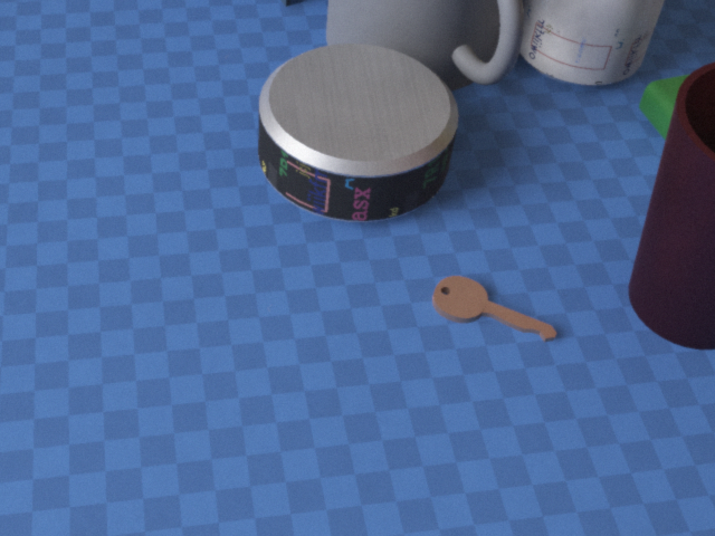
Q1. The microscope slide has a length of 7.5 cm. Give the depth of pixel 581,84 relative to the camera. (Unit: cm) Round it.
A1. 50

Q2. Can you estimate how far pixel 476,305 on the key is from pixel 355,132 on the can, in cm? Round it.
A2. 9

